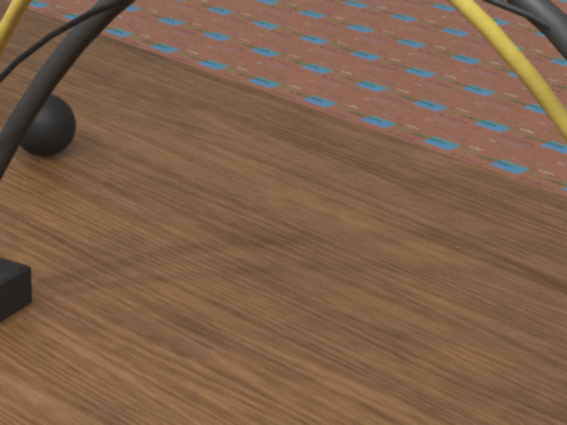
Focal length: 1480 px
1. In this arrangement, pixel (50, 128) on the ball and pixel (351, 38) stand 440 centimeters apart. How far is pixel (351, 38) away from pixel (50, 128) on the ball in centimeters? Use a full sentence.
The vector from pixel (50, 128) on the ball to pixel (351, 38) has a length of 440 centimeters.
